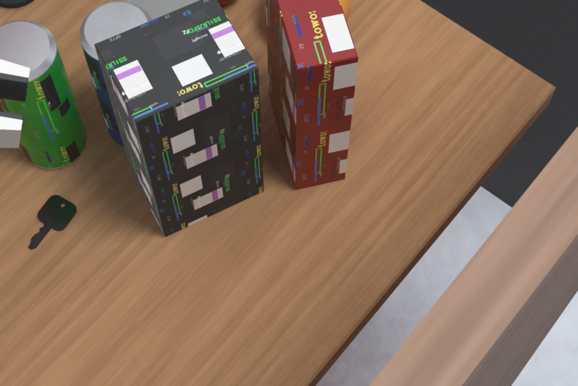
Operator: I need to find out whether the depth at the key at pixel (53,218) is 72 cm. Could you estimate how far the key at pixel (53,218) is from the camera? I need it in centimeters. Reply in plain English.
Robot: The key at pixel (53,218) is at a depth of 81 cm.
